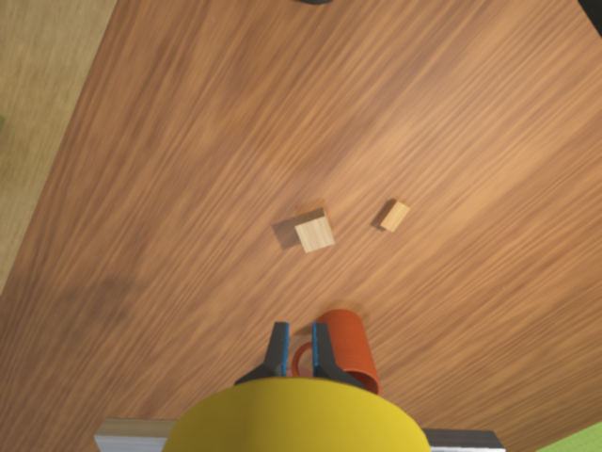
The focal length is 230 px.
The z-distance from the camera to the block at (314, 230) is 269 mm.
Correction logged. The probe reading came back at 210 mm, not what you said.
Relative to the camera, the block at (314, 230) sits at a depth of 210 mm.
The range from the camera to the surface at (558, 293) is 261 mm.
